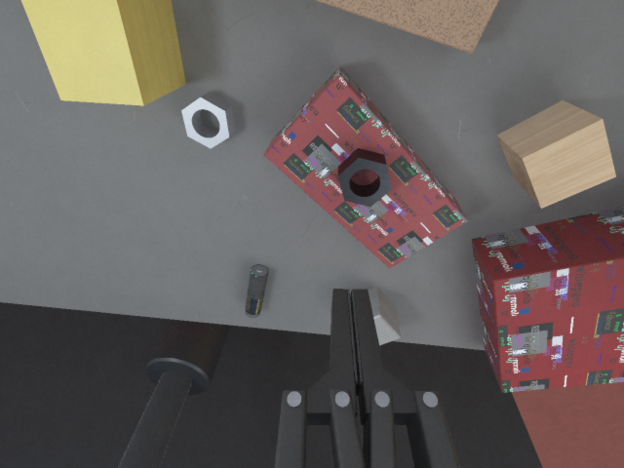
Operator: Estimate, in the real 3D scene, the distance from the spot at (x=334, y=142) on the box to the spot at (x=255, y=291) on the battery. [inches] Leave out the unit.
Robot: 7.1
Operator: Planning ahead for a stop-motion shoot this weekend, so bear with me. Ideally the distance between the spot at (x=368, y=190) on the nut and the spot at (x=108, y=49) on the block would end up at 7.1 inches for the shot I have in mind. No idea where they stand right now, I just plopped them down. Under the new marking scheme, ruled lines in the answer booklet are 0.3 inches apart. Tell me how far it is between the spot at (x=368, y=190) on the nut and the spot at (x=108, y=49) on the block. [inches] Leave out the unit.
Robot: 6.7
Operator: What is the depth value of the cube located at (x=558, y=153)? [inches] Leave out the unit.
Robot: 7.8
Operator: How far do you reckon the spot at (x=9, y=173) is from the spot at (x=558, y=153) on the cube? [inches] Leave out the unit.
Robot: 17.3
